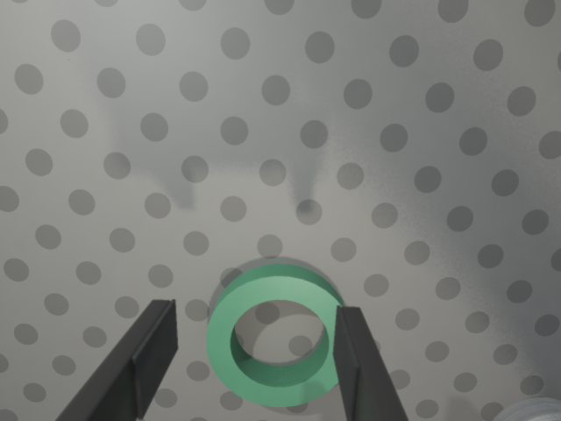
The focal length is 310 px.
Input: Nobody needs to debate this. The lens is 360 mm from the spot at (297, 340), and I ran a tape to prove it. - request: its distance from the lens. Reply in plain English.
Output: I'll go with the given 360 mm.
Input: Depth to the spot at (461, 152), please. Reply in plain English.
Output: 313 mm from the camera.
